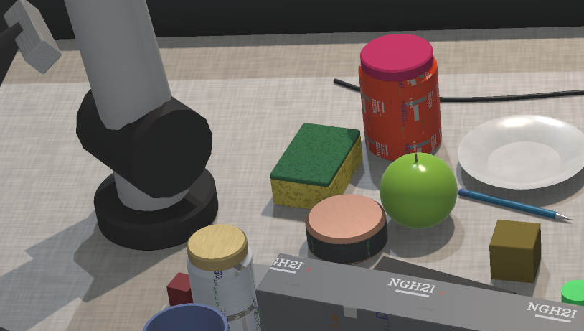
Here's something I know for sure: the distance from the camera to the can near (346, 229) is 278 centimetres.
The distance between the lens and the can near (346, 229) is 278 centimetres.
